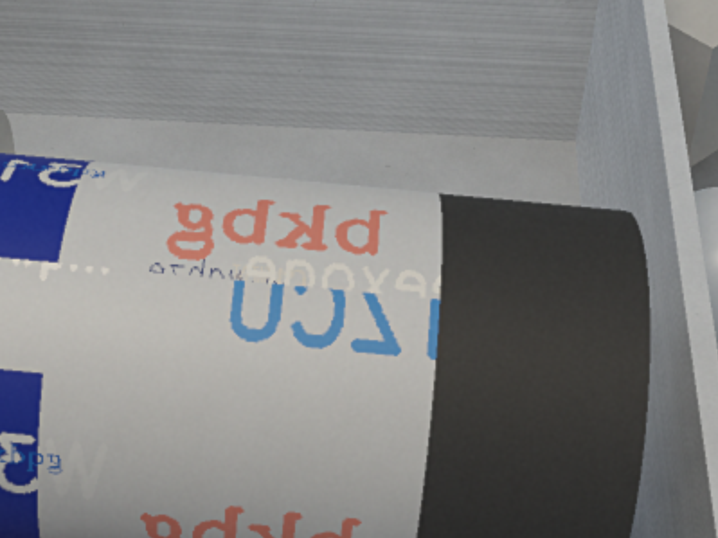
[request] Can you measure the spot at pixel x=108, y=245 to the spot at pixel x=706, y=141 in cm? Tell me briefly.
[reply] 33.8 cm or so.
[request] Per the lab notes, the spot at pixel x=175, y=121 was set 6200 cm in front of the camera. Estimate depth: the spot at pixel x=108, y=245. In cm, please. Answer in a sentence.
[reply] It's roughly 32 cm from the lens.
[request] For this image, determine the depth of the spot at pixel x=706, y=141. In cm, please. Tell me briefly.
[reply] Maybe 60.7 cm.
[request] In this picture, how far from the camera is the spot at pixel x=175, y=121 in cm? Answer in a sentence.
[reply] 6200 cm can't be right. It looks like about 61.5 cm.
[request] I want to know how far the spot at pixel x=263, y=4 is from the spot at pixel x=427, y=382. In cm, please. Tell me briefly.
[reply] Roughly 29.2 cm in a straight line.
